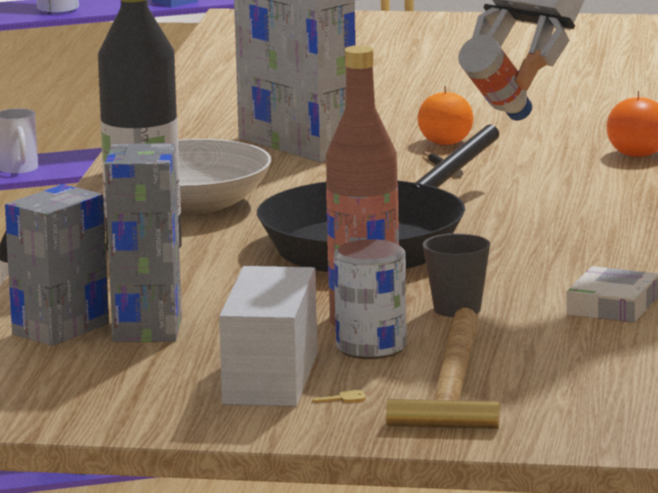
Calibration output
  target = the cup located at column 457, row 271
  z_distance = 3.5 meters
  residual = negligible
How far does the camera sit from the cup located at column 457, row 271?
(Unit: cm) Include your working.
Distance = 350.0 cm, as given
So the depth is 350.0 cm.
